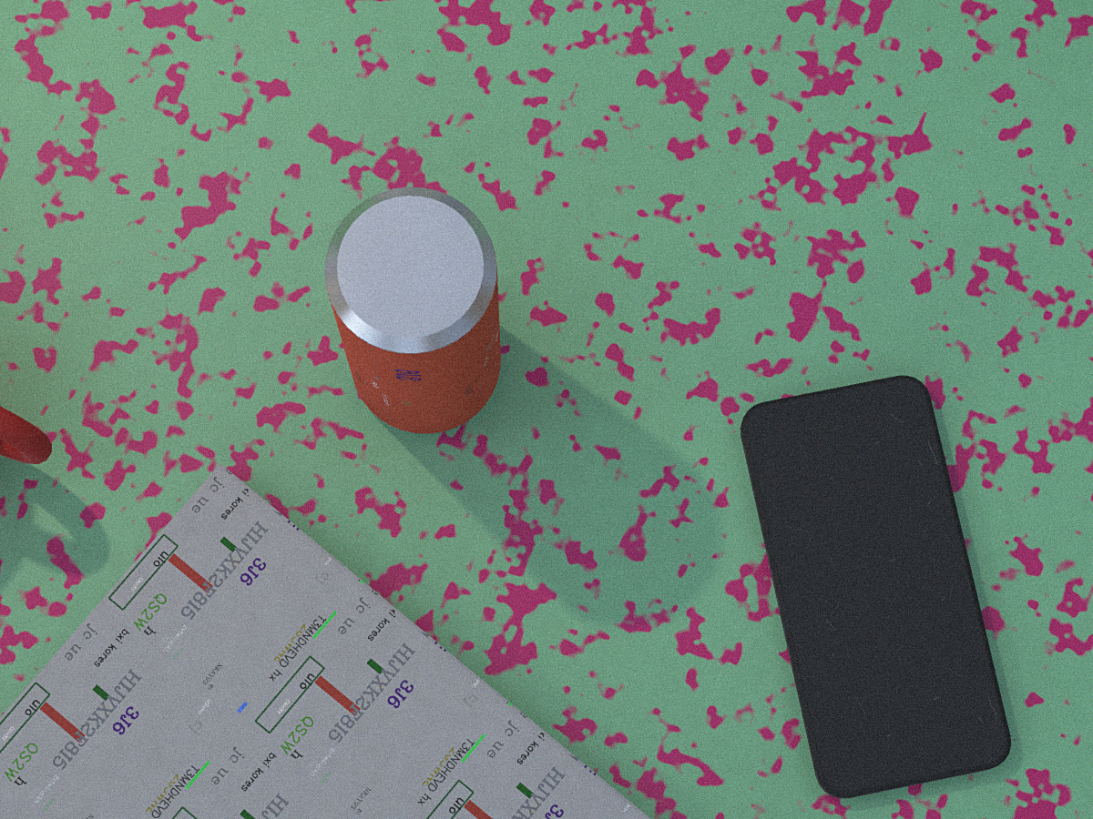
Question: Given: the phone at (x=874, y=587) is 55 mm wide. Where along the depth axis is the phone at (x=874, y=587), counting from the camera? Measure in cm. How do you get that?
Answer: Actual span ≈ 5.5 cm (as stated)
Opposite edges: (779, 607), (969, 565)
Span in pixels = √((969 − 779)² + (607 − 565)²) = 195 px
Focal length ≈ 2670 px
Depth = focal length × actual span ÷ span in pixels = 2670 × 5.5 ÷ 195 = 75.3 cm
